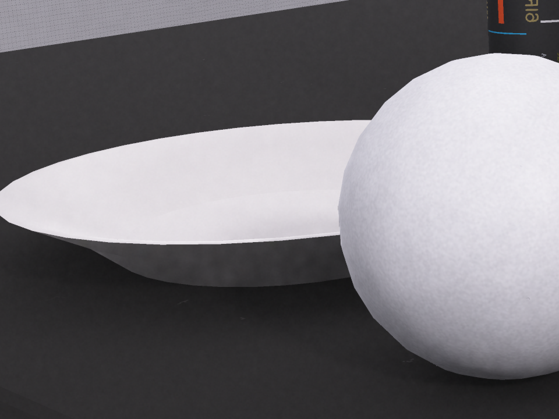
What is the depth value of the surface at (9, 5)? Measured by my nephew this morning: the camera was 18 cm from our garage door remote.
Approximately 300.4 cm.
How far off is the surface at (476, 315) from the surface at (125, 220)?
Close to 19.3 cm.
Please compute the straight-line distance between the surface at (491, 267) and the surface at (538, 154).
Straight line: 2.2 cm.
